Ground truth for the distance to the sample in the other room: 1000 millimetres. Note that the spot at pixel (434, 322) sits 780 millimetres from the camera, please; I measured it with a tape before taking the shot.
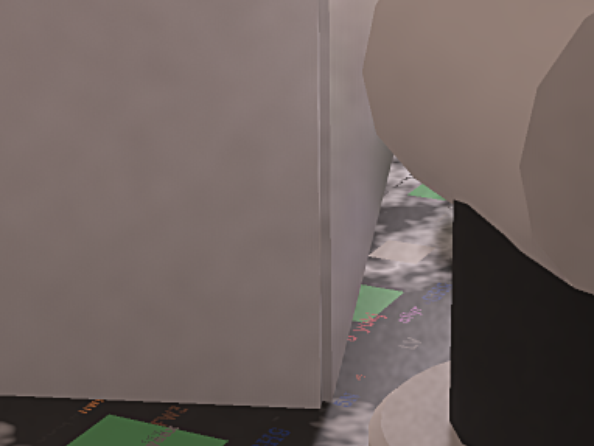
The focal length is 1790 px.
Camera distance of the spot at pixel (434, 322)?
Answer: The answer is 780 millimetres.
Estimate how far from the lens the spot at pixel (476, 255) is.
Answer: 561 millimetres from the camera.
